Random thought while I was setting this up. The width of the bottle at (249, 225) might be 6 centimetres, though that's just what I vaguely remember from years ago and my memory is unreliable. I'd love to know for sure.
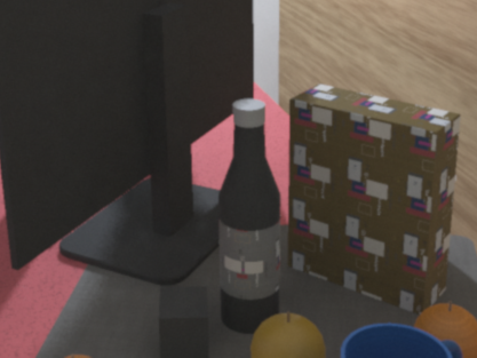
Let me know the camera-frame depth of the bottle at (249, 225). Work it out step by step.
Actual size ~ 5.8 cm
Edge pixels: (219, 216), (279, 216)
Size in the image = 279 - 219 = 60 px
Focal length ~ 820 px
Depth = focal length * actual size / size in the image = 820 * 5.8 / 60 = 79.3 cm
